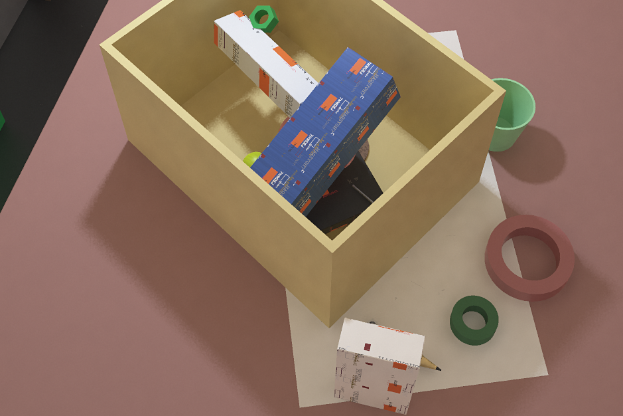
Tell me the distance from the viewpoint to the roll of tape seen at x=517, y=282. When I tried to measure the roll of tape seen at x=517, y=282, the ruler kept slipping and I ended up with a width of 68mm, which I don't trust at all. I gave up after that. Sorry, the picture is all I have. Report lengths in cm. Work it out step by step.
Physical size ~ 11.3 cm
Opposite edges: (487, 241), (571, 274)
Apparent size = sqrt((571 - 487)**2 + (274 - 241)**2) = 90 px
Focal length ~ 940 px
Depth = focal length * physical size / apparent size = 940 * 11.3 / 90 = 118.0 cm
